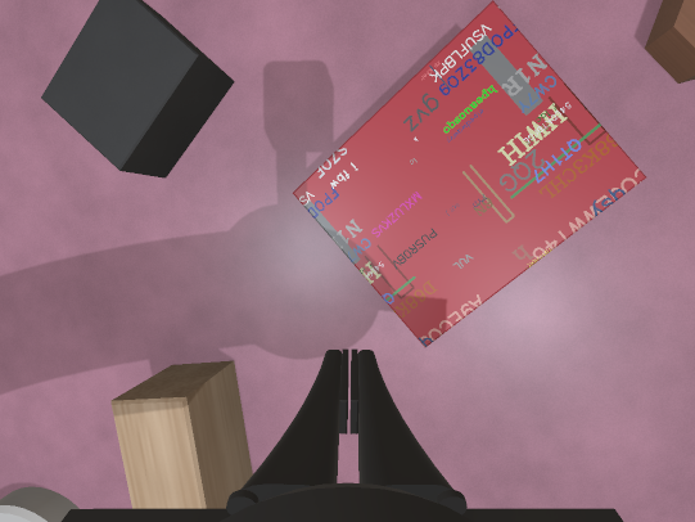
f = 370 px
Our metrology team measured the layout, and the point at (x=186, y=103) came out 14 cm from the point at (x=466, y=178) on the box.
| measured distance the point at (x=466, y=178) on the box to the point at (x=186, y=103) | 14 cm |
